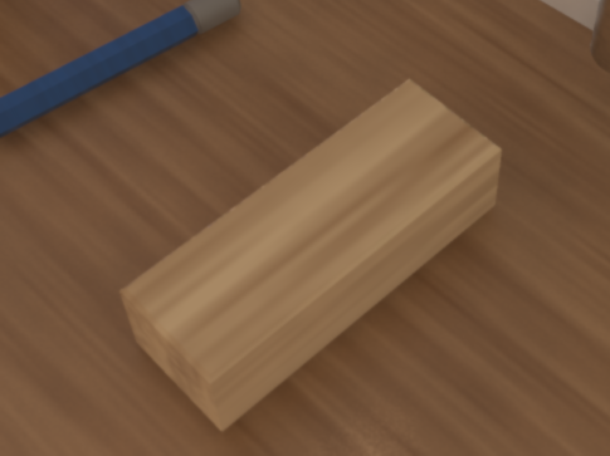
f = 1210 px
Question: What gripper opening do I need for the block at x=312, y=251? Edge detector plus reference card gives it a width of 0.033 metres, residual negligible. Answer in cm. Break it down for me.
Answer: Real span ≈ 3.3 cm (given)
So the width is 3.3 cm.
